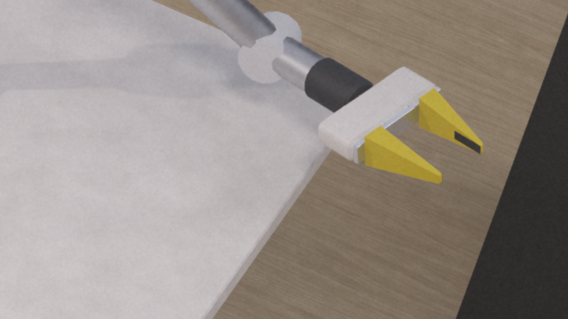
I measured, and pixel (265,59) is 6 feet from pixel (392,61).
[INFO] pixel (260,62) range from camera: 10 feet.
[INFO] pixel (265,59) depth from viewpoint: 10 feet.
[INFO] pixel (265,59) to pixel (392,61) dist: 6 feet.
